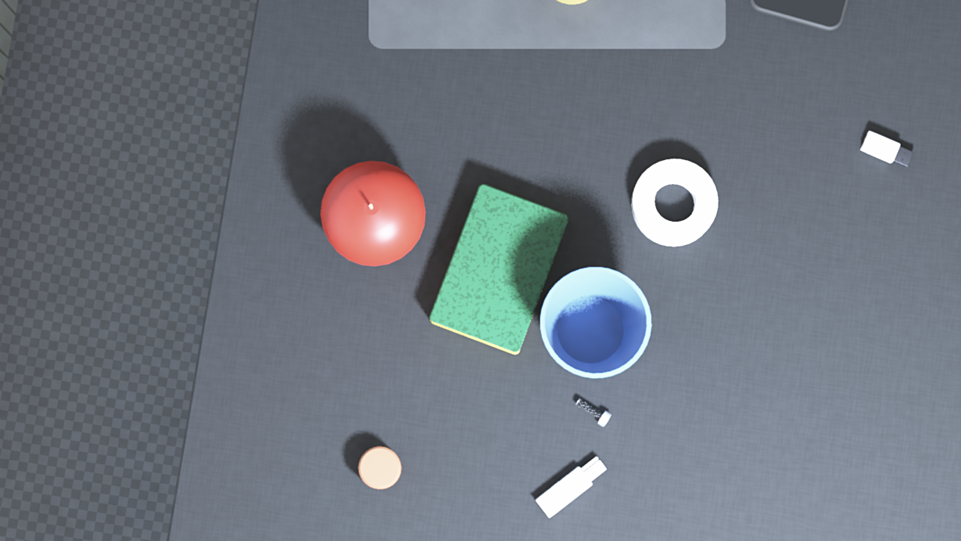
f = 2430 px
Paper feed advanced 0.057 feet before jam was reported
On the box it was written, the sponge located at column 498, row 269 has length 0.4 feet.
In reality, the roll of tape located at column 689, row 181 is 0.2 feet wide.
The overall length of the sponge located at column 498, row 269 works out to 0.4 feet.
